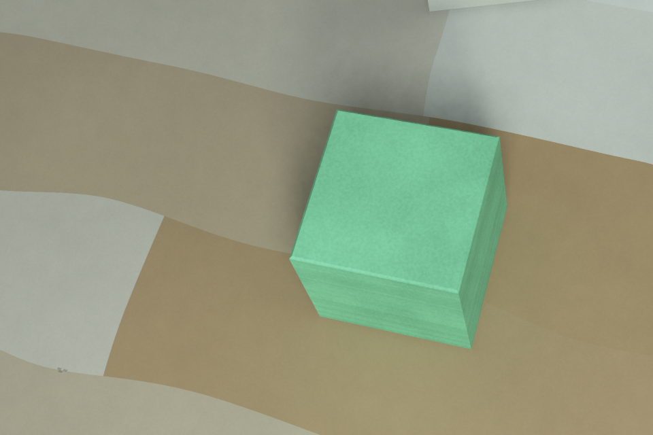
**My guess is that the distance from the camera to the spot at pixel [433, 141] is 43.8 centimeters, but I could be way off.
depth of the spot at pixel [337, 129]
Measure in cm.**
34.6 centimetres

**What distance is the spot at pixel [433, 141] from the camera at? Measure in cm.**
33.9 centimetres

